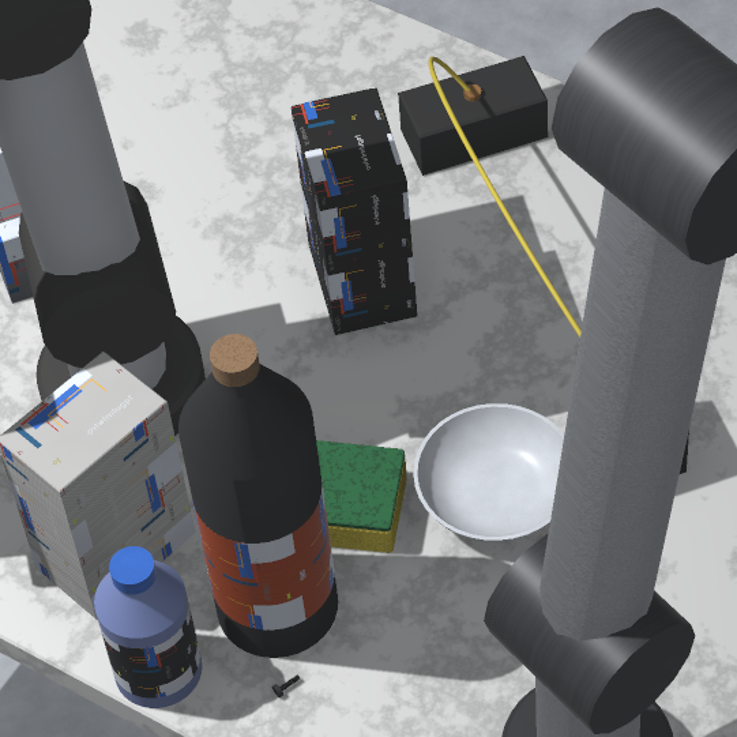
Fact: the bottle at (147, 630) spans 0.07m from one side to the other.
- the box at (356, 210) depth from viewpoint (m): 2.21
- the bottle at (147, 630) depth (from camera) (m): 2.02
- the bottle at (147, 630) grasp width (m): 0.07
